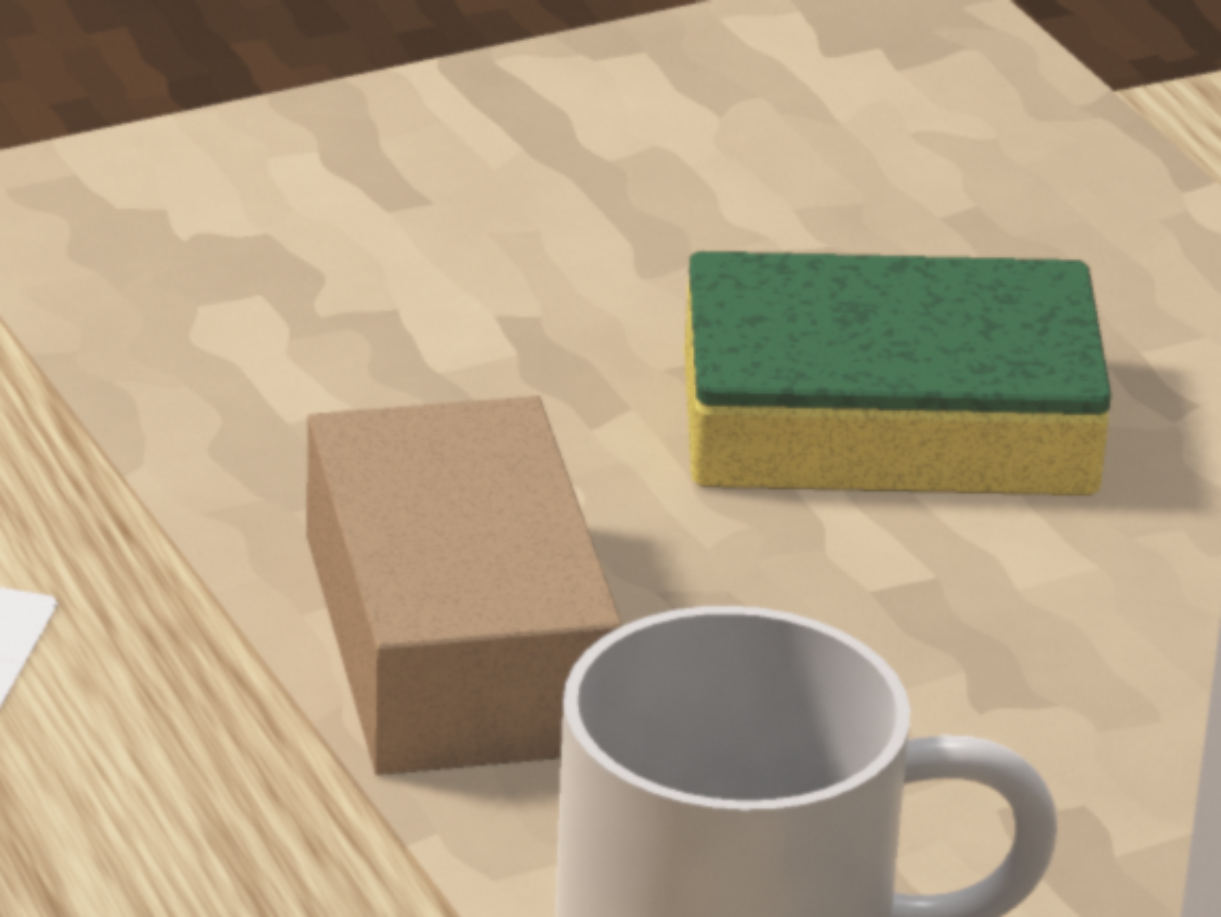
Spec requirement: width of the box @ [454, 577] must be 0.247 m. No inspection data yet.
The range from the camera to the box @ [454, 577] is 1.301 m.
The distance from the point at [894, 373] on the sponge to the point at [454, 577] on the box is 0.16 m.
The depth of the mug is 1.179 m.
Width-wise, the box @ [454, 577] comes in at 0.068 m.
